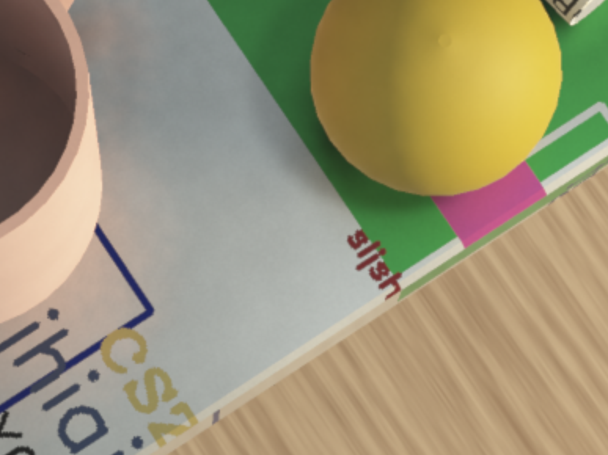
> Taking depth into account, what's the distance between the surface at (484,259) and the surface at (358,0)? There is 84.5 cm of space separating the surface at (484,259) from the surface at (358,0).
84.5 cm
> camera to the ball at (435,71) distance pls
71.1 cm
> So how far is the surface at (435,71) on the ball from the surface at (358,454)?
84.4 cm
